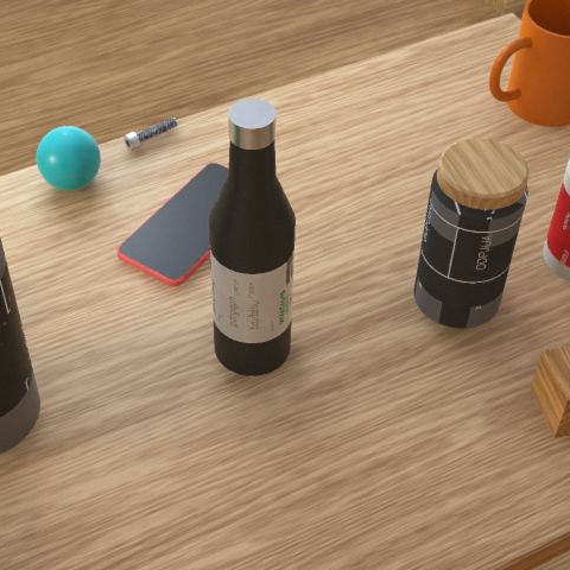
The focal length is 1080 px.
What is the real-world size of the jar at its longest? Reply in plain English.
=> The longest visible dimension of the jar is 15.2 centimeters.
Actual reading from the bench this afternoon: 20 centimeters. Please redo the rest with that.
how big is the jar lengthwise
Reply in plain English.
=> Along its longest axis, the jar measures 20 centimeters.
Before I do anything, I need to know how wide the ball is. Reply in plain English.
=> Edge to edge, the ball spans 7.1 centimeters.
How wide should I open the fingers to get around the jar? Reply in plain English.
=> Measured across, the jar comes to 8.8 centimeters.
